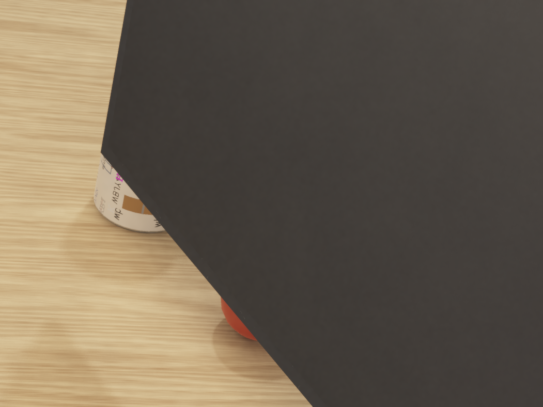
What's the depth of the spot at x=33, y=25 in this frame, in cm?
approx. 145.3 cm
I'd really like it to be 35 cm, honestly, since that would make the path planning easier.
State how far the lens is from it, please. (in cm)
approx. 145.3 cm
